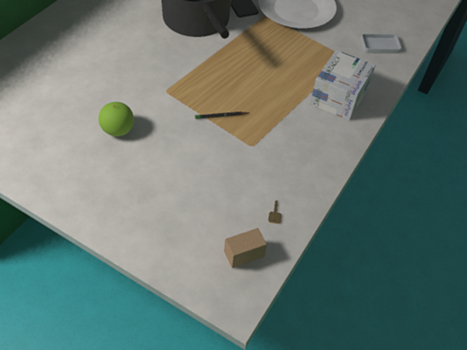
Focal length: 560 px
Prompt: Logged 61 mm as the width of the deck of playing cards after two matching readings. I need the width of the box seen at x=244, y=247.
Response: 81 mm

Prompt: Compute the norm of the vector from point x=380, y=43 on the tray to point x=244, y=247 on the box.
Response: 815 mm

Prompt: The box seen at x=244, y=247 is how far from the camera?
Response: 1089 mm

